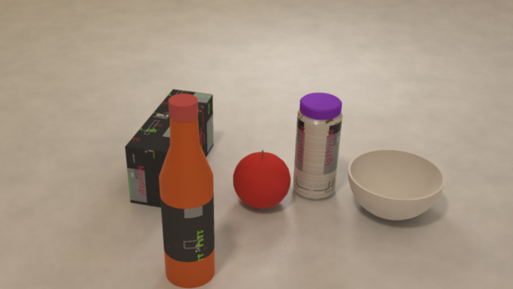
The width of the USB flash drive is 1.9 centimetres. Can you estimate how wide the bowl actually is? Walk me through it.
Distance from the camera ≈ 89.6 cm
Edge pixels: (349, 182), (442, 187)
Span in pixels = √((442 − 349)² + (187 − 182)²) = 93 px
Focal length ≈ 660 px
Actual span = distance from the camera × span in pixels ÷ focal length = 89.6 × 93 ÷ 660 = 12.6 cm
